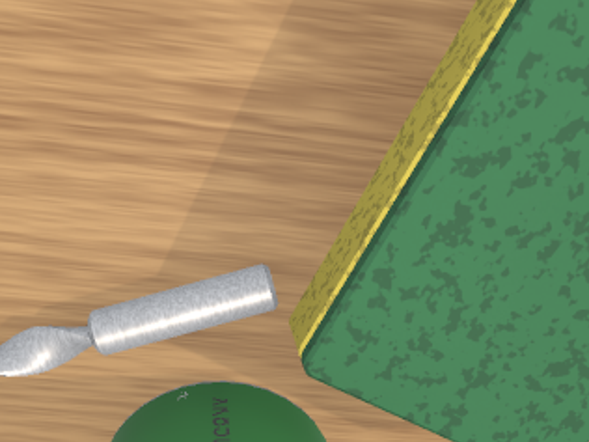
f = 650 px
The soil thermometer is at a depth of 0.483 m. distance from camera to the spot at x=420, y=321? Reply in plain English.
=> That's 0.144 m.
